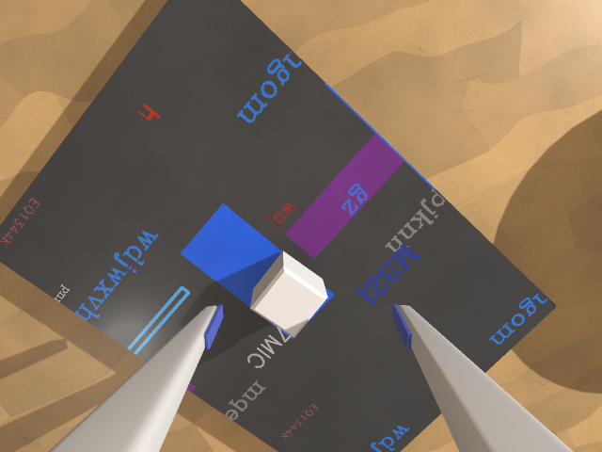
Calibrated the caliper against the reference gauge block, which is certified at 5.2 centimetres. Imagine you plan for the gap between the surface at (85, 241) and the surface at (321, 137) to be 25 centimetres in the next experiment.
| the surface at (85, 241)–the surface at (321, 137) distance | 12.4 centimetres |
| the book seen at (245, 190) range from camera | 18.5 centimetres |
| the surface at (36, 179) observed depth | 17.8 centimetres |
